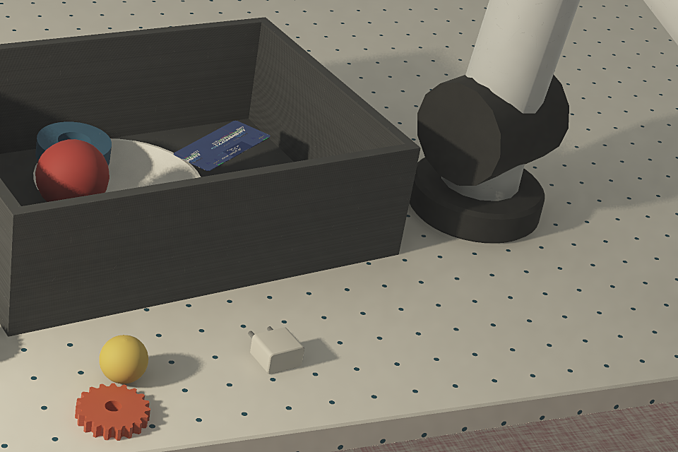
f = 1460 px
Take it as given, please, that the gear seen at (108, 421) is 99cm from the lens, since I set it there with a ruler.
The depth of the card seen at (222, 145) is 127.5cm.
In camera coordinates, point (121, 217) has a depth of 106.7cm.
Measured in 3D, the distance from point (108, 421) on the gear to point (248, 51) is 49cm.
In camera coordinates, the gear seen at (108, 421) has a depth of 99cm.
